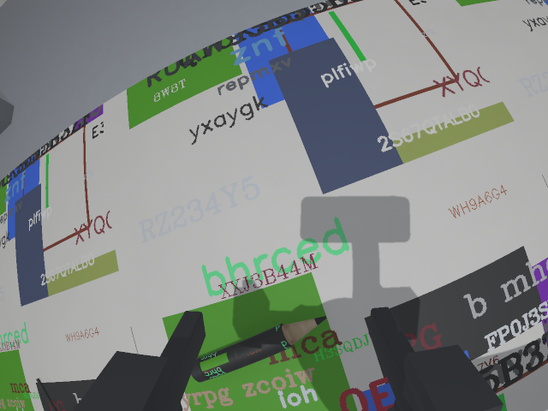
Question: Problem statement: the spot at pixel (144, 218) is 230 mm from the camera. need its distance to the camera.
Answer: 230 mm

